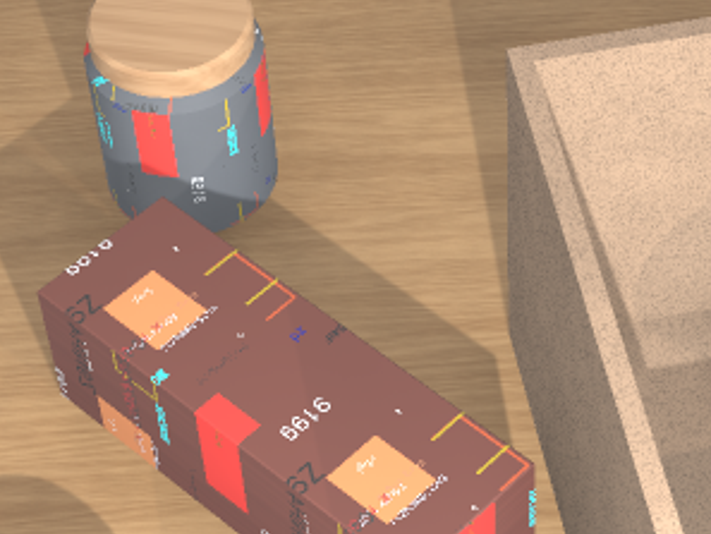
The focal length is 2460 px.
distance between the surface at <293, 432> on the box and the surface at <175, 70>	17.4 centimeters.
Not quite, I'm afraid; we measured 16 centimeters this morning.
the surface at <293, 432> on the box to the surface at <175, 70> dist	16 centimeters.
